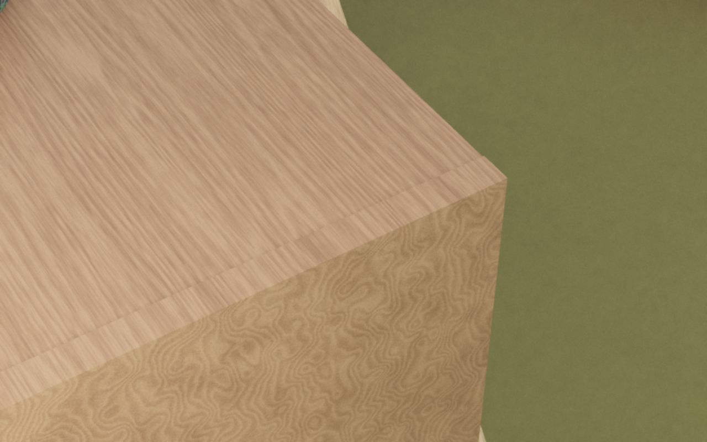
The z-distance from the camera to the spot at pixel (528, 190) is 265 centimetres.
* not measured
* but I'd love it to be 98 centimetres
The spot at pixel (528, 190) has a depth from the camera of 265 centimetres.
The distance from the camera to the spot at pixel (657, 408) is 230 centimetres.
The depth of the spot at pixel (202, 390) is 62 centimetres.
